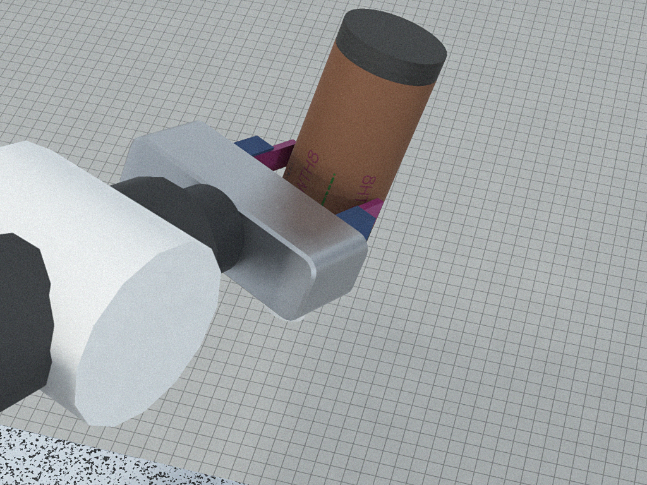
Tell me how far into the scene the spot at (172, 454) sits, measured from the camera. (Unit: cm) 213.7cm.
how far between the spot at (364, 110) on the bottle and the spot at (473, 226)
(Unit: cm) 164.1cm.
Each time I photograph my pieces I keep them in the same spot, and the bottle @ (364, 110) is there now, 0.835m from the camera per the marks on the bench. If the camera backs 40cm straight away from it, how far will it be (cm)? 123.5cm.
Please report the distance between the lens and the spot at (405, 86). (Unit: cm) 82.8cm.
